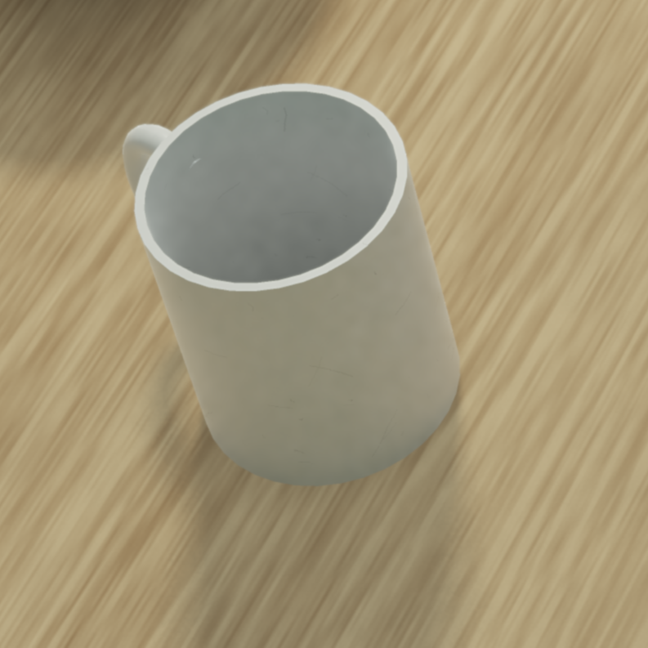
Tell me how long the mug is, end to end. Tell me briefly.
Around 13cm, longest side.
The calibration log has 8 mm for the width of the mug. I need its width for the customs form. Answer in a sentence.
Roughly 8cm. The 8 mm figure must have the wrong number or unit.
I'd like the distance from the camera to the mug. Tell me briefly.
Depth: 109cm.
